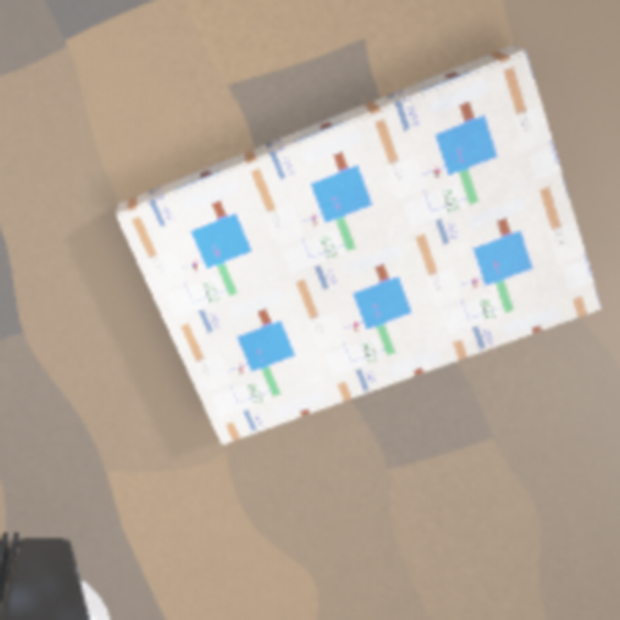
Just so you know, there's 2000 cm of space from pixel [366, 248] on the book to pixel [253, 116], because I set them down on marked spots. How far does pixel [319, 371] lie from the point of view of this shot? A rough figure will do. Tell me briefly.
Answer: Roughly 44 cm from the viewpoint.
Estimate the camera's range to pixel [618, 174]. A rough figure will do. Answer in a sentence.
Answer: That's 43 cm.
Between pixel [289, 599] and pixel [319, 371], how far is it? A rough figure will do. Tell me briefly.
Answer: 14 cm
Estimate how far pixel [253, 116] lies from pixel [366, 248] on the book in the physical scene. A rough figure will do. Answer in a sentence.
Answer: About 7 cm, going by the photo. Is 2000 cm a typo?
